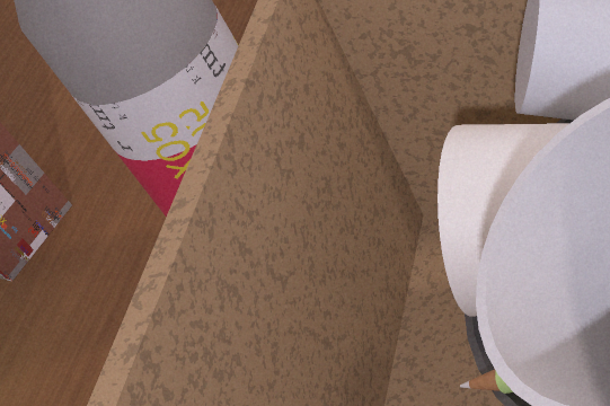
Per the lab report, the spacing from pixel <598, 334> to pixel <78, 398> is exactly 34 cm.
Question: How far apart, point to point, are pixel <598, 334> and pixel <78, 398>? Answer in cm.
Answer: 34

